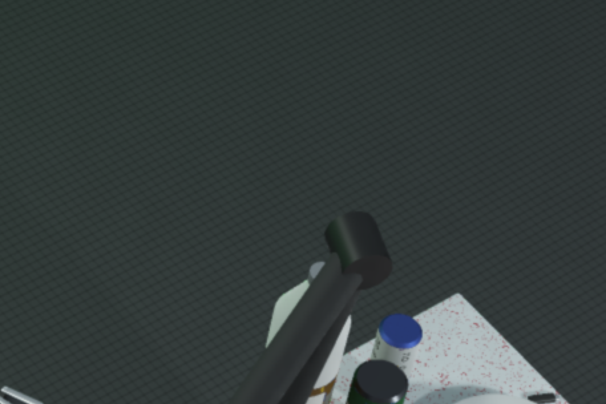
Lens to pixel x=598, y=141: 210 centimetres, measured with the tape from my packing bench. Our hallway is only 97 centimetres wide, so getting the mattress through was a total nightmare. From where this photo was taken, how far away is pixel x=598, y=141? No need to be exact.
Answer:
210 centimetres
